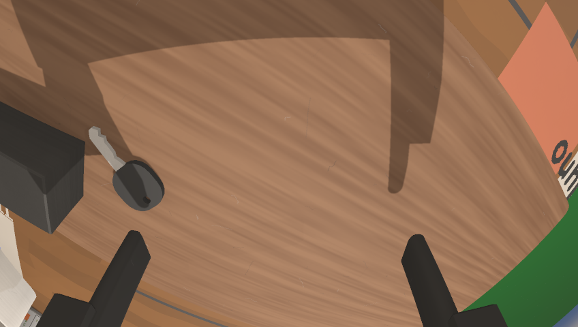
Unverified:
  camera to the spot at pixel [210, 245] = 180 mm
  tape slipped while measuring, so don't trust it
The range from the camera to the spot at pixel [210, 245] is 138 mm.
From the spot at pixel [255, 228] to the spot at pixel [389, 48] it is 97 mm.
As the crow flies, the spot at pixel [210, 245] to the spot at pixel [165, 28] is 102 mm.
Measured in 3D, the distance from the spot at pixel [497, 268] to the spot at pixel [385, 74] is 170 mm.
